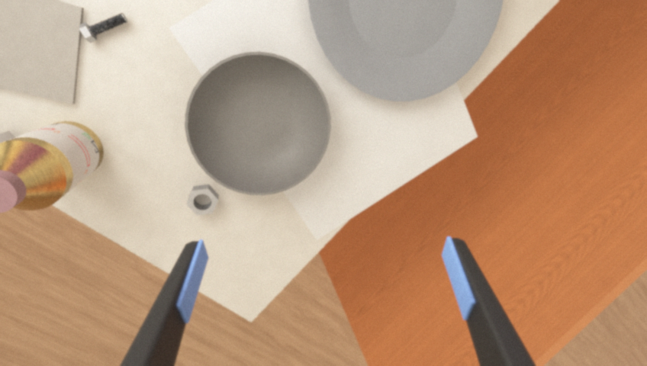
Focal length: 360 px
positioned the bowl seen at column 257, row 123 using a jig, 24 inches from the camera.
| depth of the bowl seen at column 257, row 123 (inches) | 24 |
